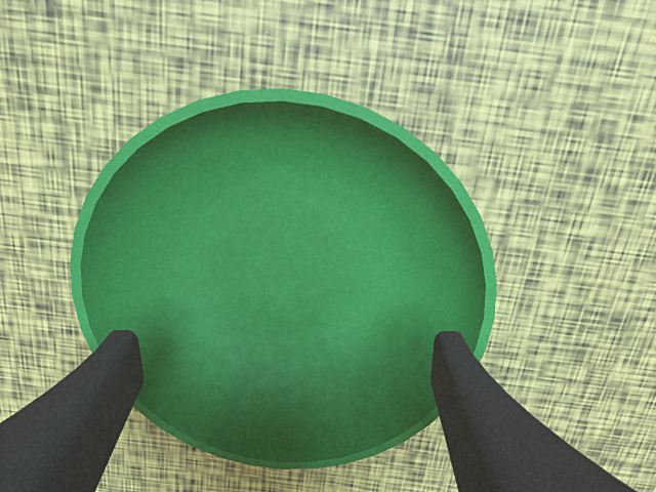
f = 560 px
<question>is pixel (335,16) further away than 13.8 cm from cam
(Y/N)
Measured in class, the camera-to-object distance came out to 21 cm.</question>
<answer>Y.</answer>
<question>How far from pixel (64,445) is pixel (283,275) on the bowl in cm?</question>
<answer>12.5</answer>
